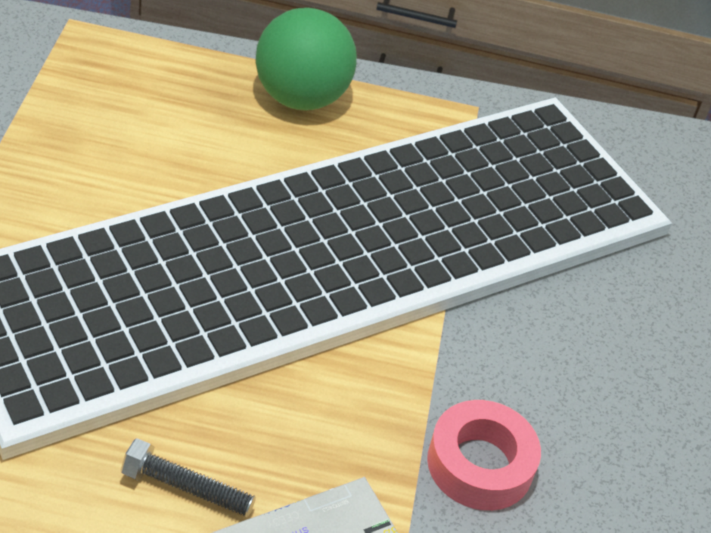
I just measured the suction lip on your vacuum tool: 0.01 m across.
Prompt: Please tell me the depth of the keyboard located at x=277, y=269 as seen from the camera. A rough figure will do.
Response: 0.77 m

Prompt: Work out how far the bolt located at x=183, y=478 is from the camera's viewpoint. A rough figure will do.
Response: 0.67 m

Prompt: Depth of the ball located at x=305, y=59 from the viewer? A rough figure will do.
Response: 0.85 m

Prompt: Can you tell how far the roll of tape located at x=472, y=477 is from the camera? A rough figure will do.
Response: 0.68 m

